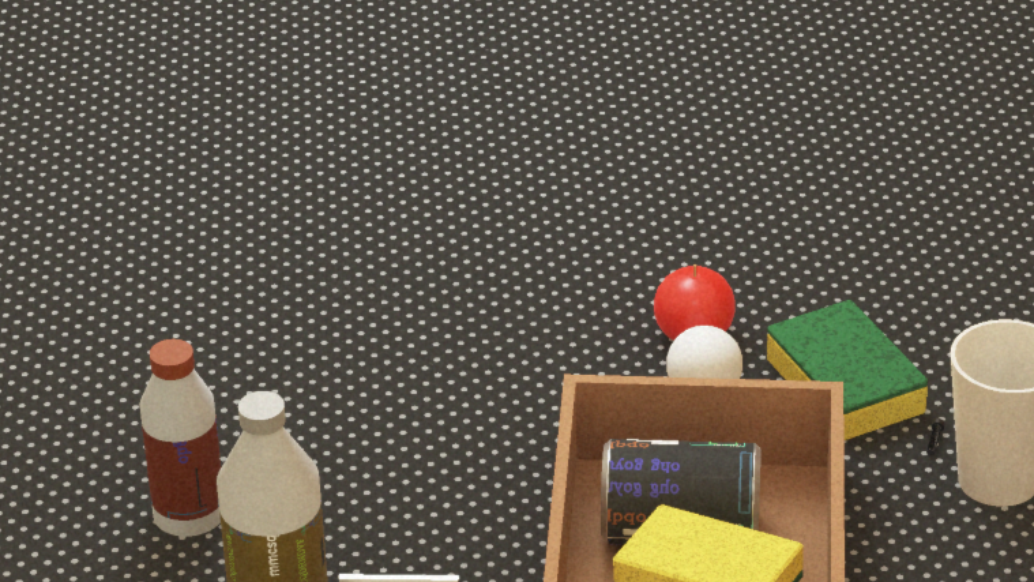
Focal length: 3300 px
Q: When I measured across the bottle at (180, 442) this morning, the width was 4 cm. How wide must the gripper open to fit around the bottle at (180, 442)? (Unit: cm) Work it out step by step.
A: Actual size = 4.0 cm (from the question)
No estimate is needed, so the answer is 4.0 cm.
